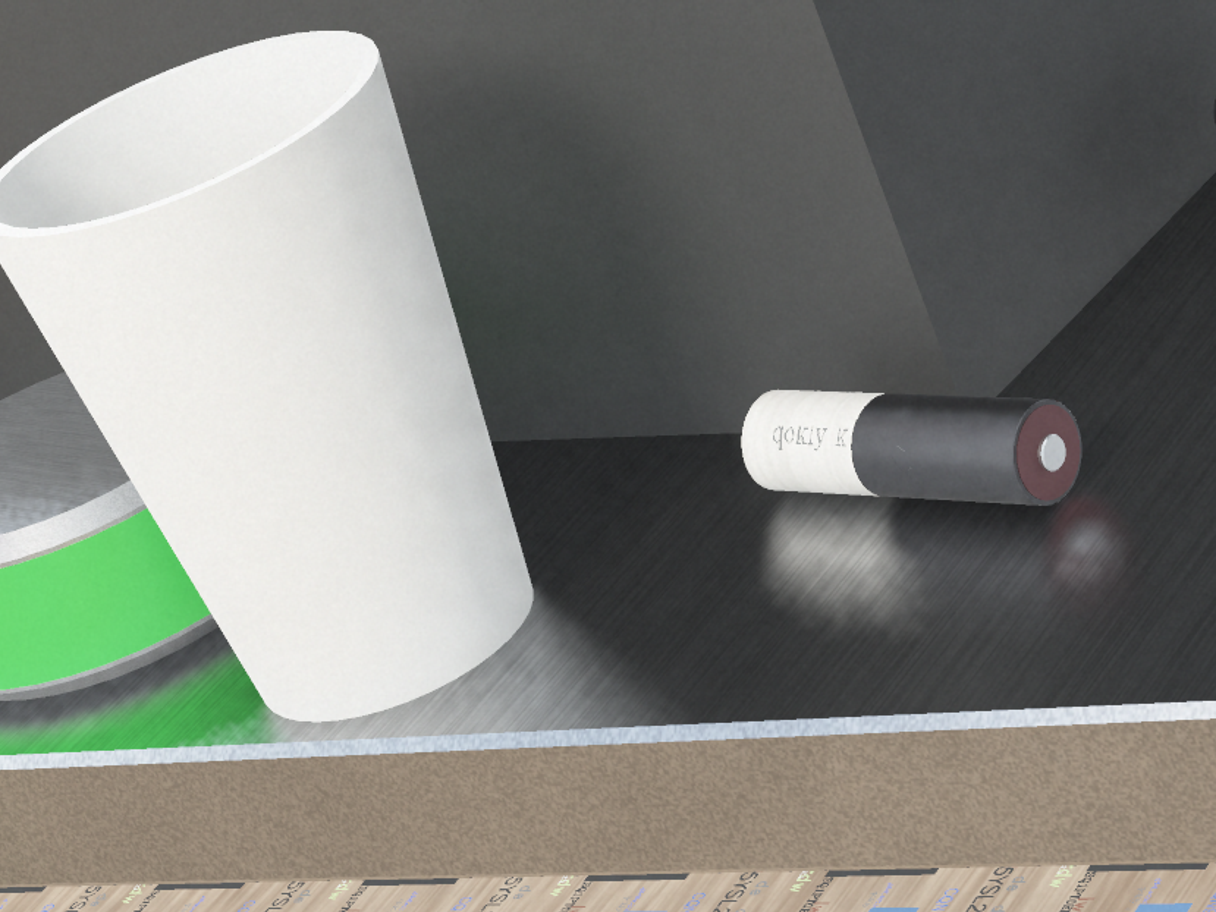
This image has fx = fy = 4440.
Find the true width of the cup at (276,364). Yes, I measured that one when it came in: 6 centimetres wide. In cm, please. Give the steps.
Actual size ≈ 6.0 cm (from the question)
So the width is 6.0 cm.
